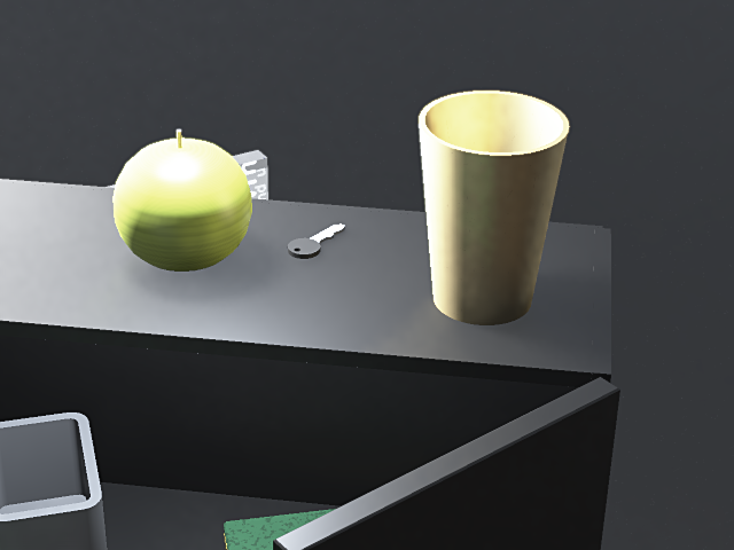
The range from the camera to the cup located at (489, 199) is 755 mm.
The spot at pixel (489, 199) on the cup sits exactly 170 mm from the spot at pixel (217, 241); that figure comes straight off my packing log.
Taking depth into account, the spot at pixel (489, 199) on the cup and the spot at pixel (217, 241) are 170 mm apart.
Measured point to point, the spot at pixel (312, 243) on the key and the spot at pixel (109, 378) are 231 mm apart.
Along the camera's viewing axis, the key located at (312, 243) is 951 mm out.
